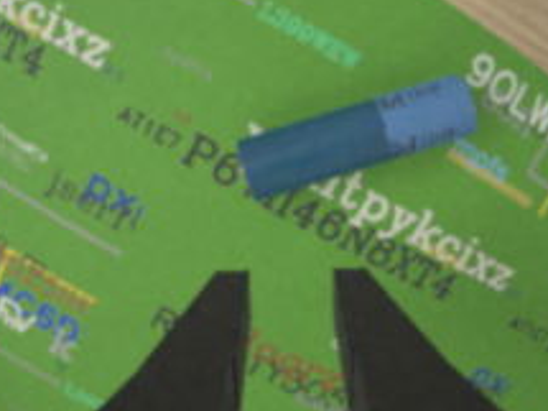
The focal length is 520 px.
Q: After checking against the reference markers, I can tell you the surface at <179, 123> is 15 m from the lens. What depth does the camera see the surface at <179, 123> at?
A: That 15 m doesn't fit this picture. I'd estimate 15 cm.
